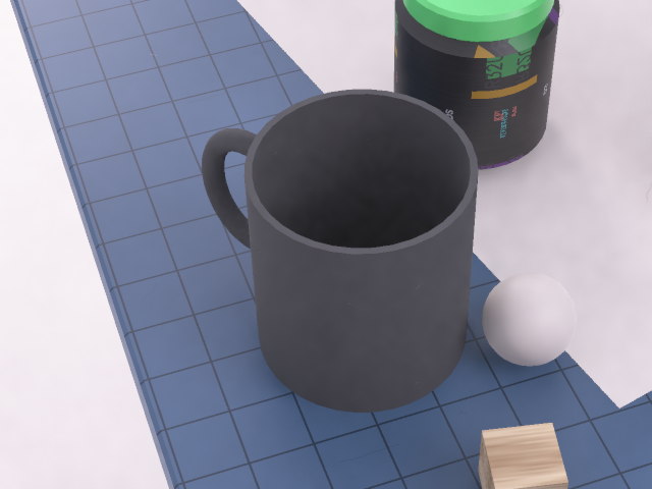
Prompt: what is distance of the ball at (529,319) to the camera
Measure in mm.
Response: 621 millimeters

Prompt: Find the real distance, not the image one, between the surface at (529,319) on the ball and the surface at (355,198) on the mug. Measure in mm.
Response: 99 millimeters

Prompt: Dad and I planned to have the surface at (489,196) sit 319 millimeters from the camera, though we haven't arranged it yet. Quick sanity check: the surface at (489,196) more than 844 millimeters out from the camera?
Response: nope

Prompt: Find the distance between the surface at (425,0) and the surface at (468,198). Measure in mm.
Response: 126 millimeters

